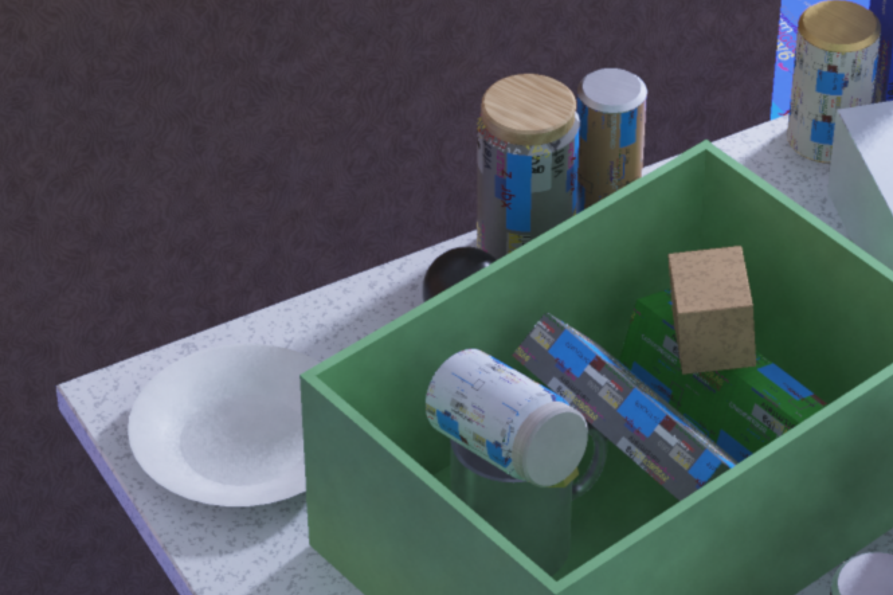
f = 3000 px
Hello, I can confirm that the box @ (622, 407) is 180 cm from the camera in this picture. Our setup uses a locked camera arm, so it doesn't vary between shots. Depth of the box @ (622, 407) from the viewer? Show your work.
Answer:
Distance from the camera = 180.0 cm (as stated)
There's nothing to calculate: the depth is 180.0 cm.
